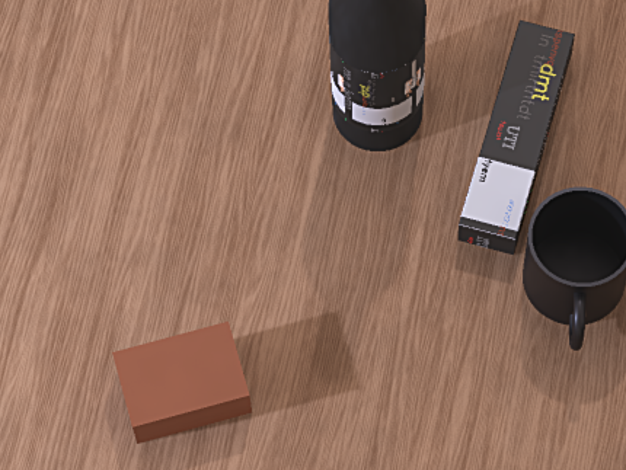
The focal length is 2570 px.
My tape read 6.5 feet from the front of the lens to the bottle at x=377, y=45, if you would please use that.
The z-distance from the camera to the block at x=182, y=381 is 6.7 feet.
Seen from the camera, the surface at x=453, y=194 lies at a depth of 7 feet.
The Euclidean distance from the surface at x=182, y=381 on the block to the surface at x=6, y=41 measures 1.2 feet.
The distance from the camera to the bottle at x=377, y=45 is 6.5 feet.
